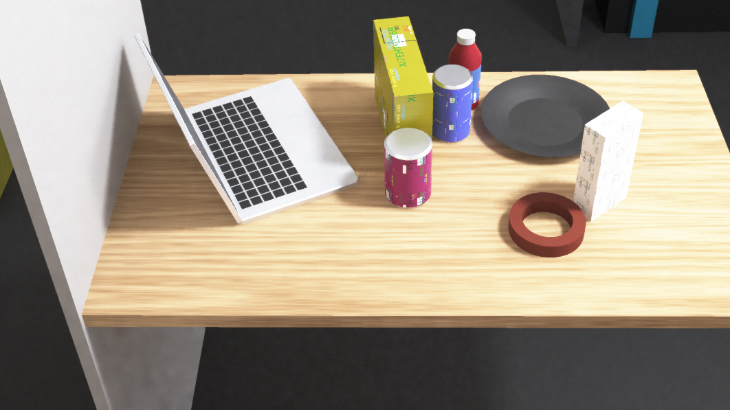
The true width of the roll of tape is 0.11 m.
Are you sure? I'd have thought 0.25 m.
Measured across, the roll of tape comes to 0.11 m.
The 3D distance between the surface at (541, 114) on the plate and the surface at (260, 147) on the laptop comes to 0.49 m.
